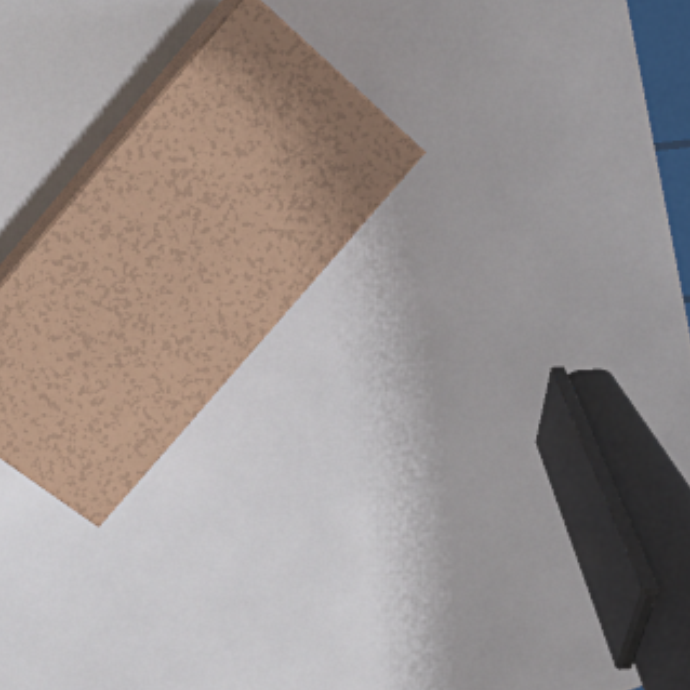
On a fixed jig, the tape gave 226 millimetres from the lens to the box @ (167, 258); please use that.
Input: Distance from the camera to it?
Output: 226 millimetres
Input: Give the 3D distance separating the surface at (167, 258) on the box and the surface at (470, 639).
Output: 173 millimetres
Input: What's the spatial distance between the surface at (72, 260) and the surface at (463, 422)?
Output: 136 millimetres
